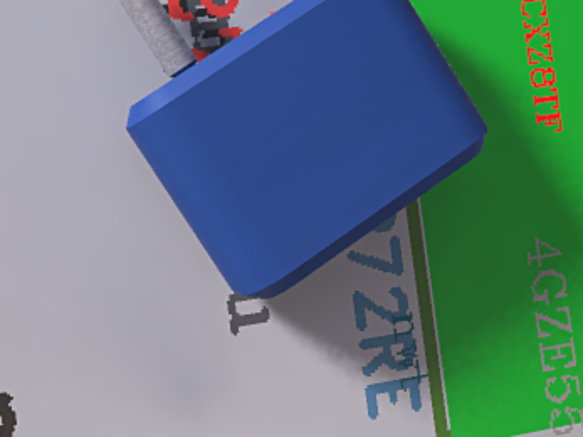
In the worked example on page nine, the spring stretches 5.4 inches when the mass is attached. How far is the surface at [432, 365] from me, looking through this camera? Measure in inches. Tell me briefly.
About 5.7 inches.
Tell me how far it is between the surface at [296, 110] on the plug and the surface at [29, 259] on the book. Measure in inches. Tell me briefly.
approx 1.6 inches
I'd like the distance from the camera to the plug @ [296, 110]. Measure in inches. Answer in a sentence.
The plug @ [296, 110] sits about 4.7 inches away.
